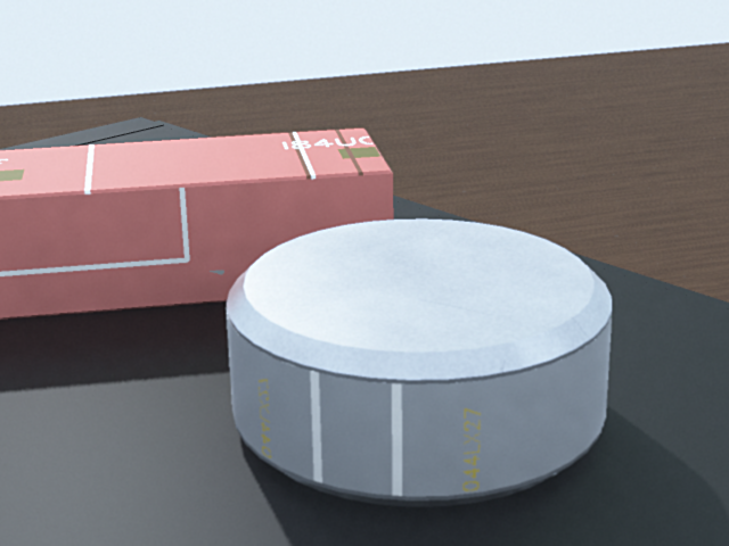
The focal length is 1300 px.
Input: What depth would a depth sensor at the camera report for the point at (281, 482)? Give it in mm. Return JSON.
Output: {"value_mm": 275}
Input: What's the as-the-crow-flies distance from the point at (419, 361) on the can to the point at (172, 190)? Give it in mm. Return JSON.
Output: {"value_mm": 124}
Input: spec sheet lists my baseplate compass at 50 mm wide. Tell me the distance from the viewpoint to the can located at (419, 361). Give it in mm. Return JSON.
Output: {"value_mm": 252}
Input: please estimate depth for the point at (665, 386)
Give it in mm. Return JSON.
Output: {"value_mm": 314}
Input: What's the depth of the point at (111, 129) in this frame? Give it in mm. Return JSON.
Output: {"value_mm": 535}
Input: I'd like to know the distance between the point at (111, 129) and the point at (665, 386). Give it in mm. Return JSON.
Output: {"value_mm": 296}
